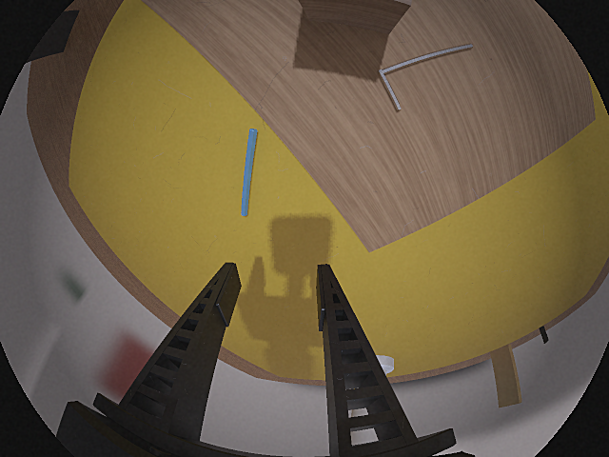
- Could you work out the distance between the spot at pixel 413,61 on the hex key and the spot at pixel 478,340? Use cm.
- A straight line from the spot at pixel 413,61 on the hex key to the spot at pixel 478,340 would be 43.5 cm long.
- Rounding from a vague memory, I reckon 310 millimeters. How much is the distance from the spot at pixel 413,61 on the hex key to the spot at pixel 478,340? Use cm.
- As the crow flies, the spot at pixel 413,61 on the hex key to the spot at pixel 478,340 is 43.5 cm.
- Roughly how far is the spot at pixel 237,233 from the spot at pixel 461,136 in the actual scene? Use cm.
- In the real scene, the spot at pixel 237,233 and the spot at pixel 461,136 are separated by 18.5 cm, point to point.
